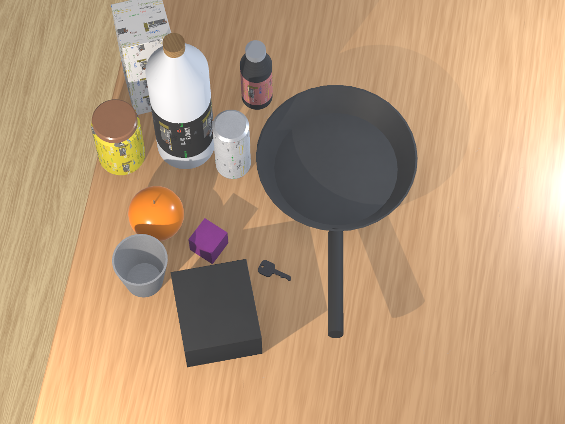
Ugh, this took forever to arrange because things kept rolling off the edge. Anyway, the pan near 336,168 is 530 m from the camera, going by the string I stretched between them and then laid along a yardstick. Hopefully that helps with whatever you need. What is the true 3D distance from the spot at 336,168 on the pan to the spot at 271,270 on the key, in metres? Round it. 0.2 m
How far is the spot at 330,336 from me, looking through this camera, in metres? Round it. About 2.3 m from the camera.
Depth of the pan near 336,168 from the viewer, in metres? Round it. I think there's been a mix-up: it looks like 2.5 m, not 530 m.
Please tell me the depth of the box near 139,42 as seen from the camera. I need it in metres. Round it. About 2.3 m.
